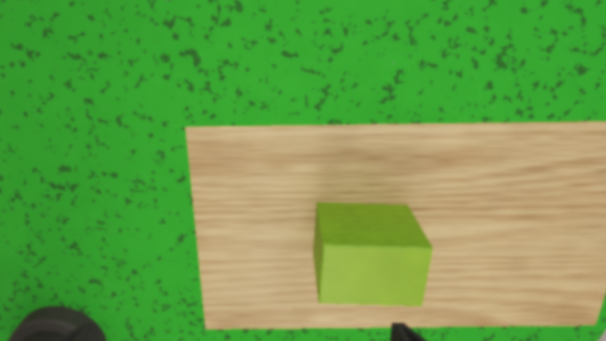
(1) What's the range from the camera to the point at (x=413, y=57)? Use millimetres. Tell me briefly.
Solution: 332 mm or so.
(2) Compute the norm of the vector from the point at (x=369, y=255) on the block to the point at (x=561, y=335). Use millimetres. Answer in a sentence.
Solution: That's roughly 271 mm.
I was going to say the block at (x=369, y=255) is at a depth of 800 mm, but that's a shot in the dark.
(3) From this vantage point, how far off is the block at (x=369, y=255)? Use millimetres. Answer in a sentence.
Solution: I'd estimate 318 mm.
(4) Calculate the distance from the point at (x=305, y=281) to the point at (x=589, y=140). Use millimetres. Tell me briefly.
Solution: Close to 275 mm.
